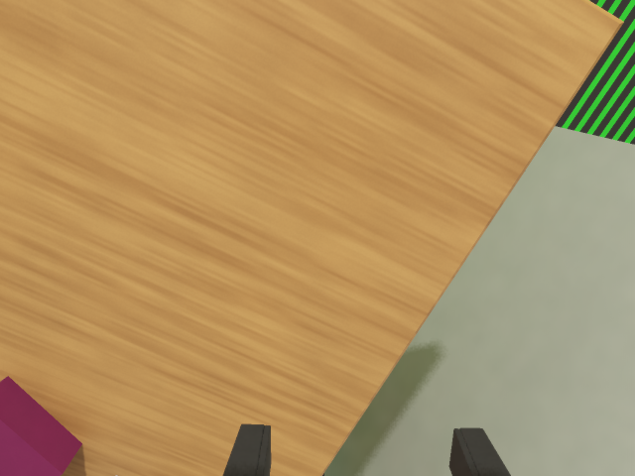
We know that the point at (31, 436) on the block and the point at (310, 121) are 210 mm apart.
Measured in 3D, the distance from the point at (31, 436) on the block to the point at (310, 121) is 210 mm.
